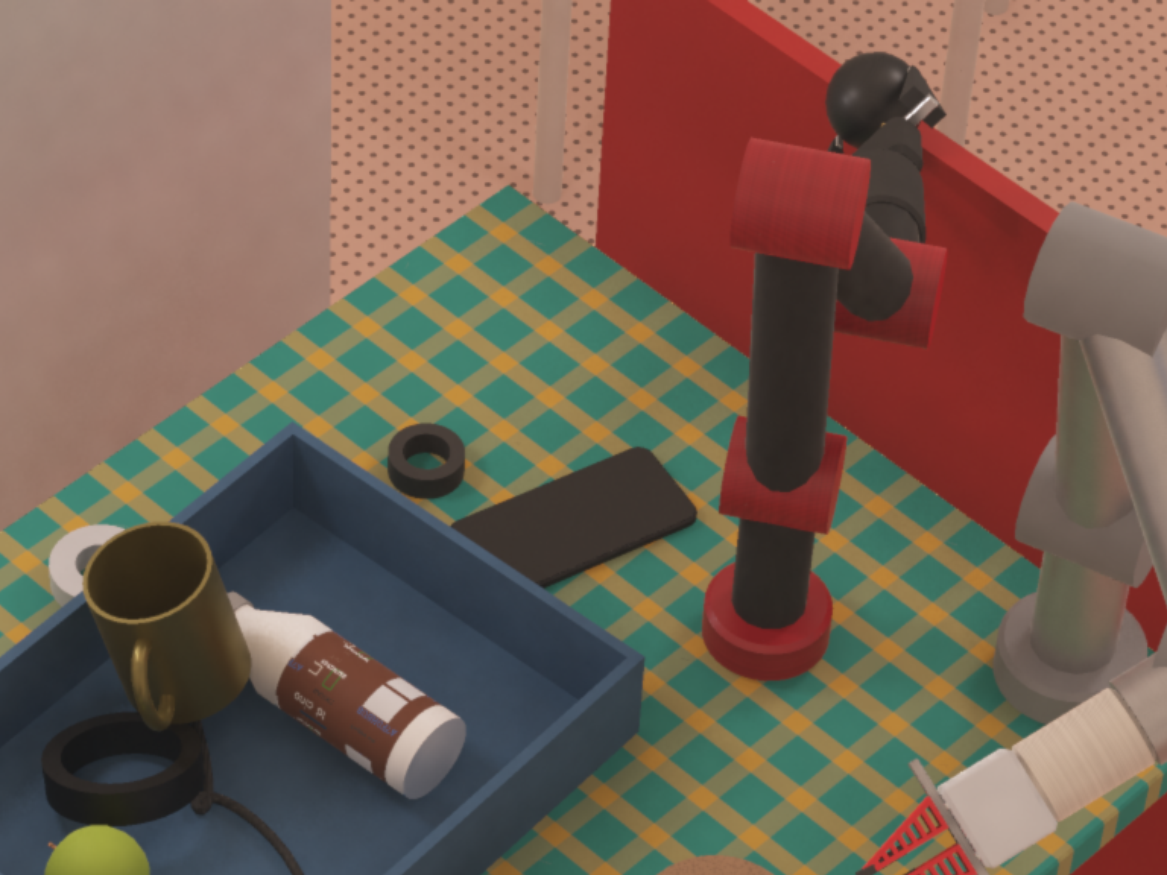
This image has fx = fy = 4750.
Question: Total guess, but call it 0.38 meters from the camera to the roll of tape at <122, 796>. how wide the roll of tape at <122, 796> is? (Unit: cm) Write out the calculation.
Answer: Depth ≈ 294.9 cm
Endpoints: (44, 777), (203, 760)
Span in the image = √((203 − 44)² + (777 − 760)²) = 160 px
Actual span = depth × span in the image / focal length = 294.9 × 160 / 4750 = 9.9 cm
